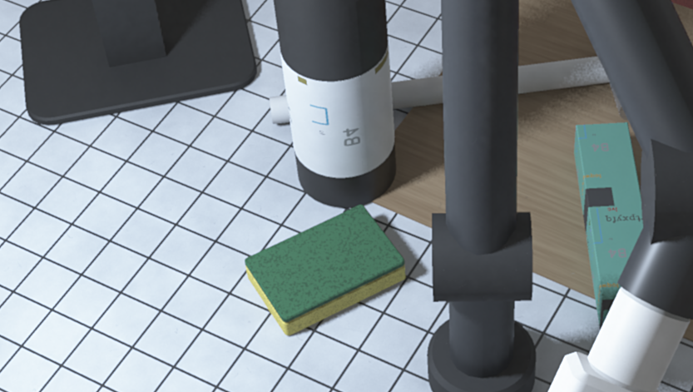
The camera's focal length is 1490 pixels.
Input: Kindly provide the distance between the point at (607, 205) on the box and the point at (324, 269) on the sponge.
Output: 239 mm
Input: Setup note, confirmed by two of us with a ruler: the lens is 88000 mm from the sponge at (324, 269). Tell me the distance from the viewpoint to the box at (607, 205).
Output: 1233 mm
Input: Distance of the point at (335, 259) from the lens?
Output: 1234 mm
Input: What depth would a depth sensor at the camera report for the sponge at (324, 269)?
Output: I think there's been a mix-up: it looks like 1228 mm, not 88000 mm.
